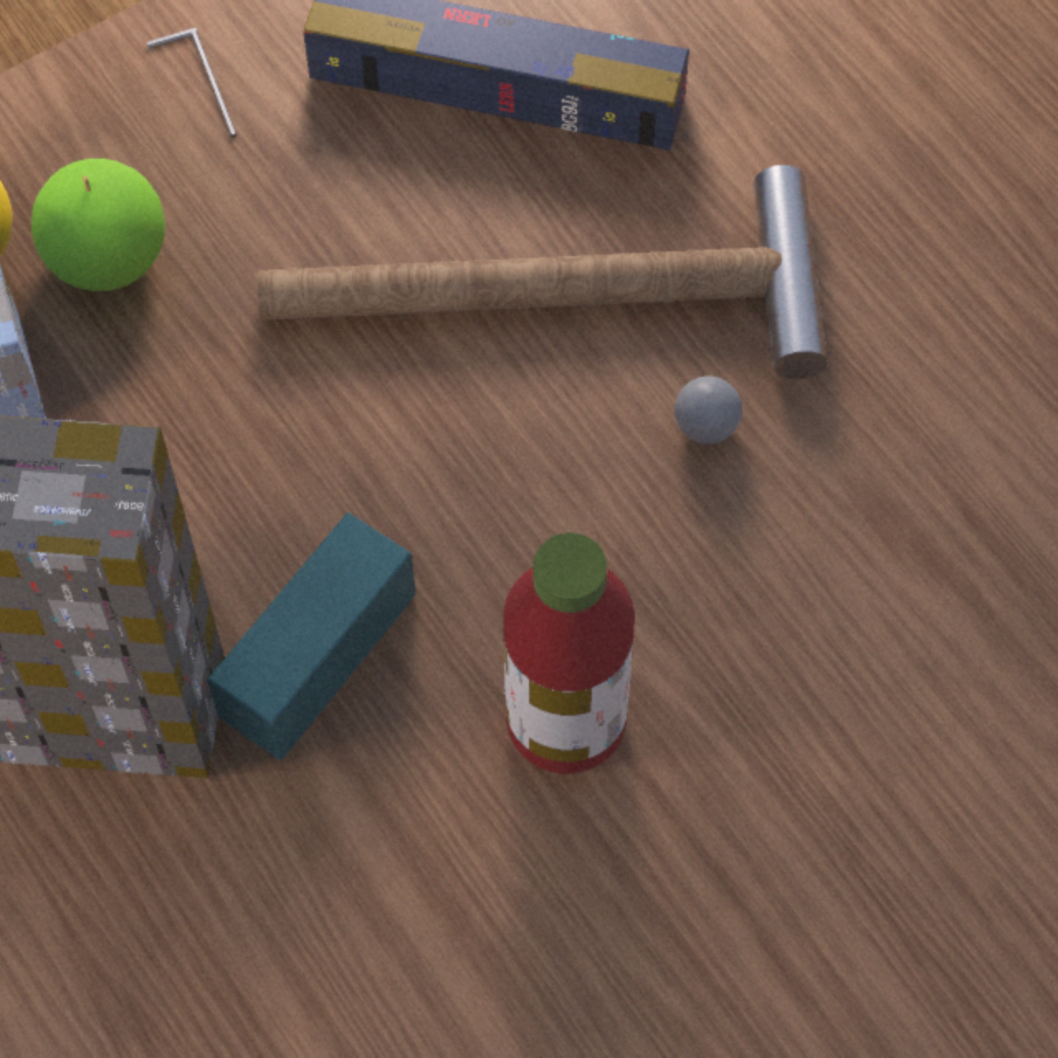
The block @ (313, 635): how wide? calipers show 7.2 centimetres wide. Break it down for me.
Real span ≈ 7.2 cm, as given
There's nothing to calculate: the width is 7.2 cm.
